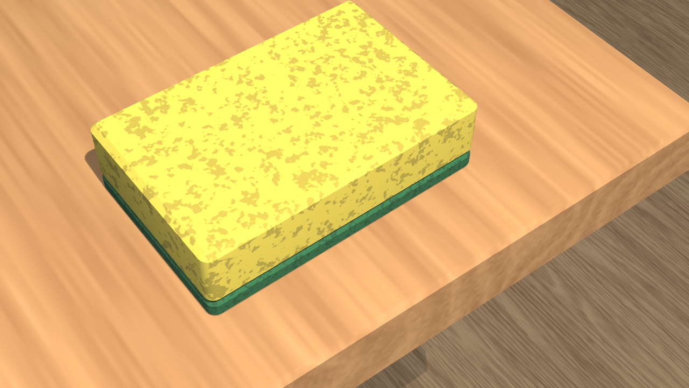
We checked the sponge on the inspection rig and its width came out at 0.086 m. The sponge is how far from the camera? 0.37 m
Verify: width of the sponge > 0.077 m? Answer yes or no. yes
